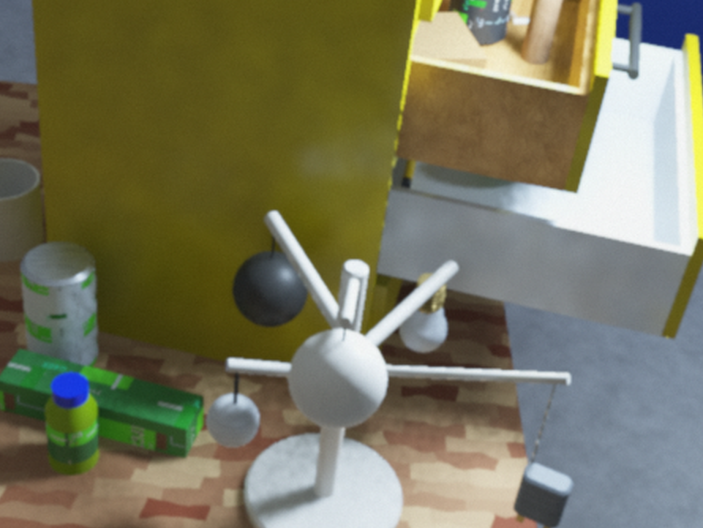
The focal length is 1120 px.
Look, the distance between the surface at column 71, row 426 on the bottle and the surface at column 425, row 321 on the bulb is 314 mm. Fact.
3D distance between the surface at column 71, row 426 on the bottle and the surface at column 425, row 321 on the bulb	314 mm
